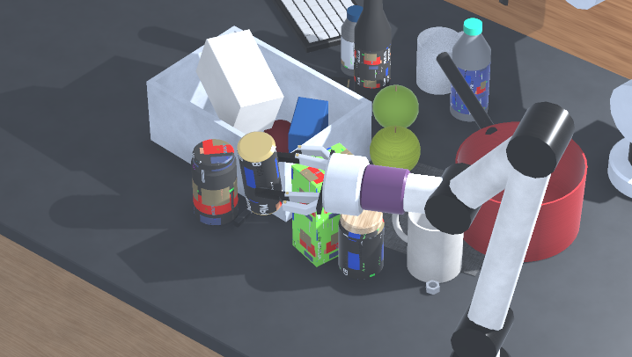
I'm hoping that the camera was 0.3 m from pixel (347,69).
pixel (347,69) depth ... 3.63 m
